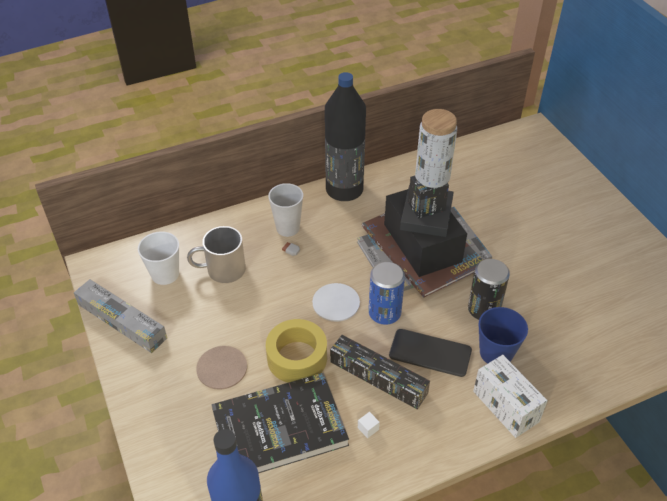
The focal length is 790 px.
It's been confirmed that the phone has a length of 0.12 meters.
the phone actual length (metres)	0.12
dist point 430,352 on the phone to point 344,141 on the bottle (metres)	0.39
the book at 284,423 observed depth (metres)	1.12
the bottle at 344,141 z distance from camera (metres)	1.34
